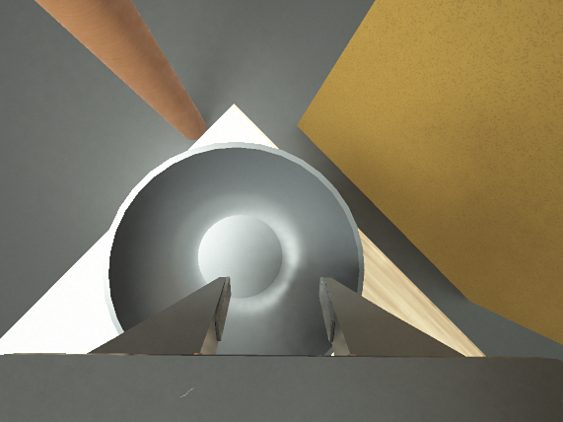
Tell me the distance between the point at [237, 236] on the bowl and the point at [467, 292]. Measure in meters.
approximately 1.108 m
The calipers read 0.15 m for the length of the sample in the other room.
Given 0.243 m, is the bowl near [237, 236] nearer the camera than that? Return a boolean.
true
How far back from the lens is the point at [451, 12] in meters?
approximately 0.304 m
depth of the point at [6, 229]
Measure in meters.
approximately 0.888 m
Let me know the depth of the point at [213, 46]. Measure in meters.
approximately 0.933 m
